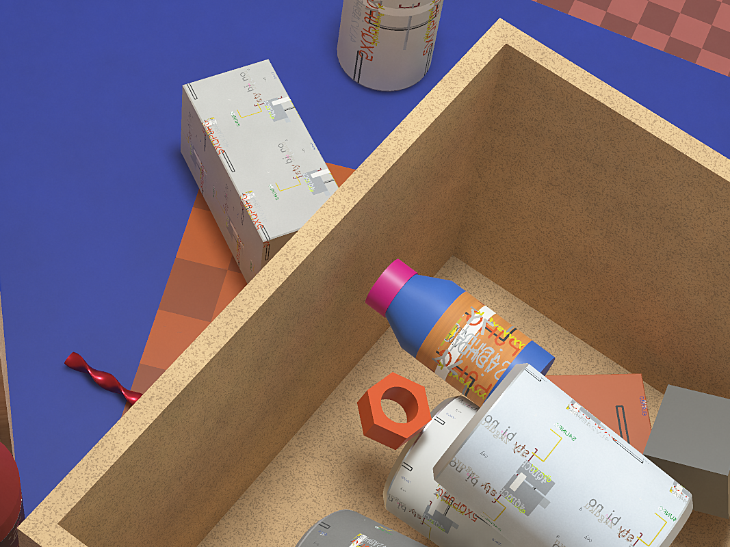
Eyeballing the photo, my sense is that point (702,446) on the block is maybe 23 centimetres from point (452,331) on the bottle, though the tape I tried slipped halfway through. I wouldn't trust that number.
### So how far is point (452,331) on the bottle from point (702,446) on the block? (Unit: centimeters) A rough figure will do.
Roughly 18 centimetres

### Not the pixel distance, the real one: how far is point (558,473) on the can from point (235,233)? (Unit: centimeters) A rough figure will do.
Roughly 37 centimetres

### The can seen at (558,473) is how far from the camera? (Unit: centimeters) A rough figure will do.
Roughly 89 centimetres

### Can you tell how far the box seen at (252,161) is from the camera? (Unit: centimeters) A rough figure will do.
Roughly 117 centimetres

